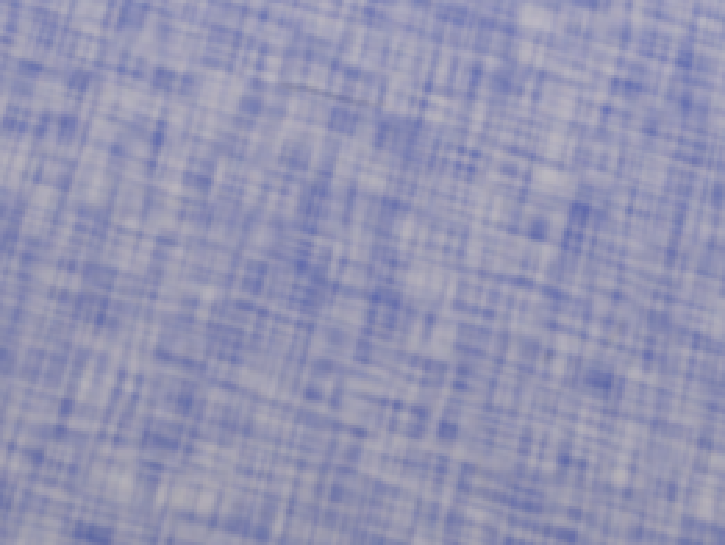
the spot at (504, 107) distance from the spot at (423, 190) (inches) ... 0.8
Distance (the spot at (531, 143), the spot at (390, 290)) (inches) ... 1.4
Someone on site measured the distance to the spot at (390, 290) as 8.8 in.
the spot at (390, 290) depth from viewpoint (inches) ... 8.8
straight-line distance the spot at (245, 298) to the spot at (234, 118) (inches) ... 1.2
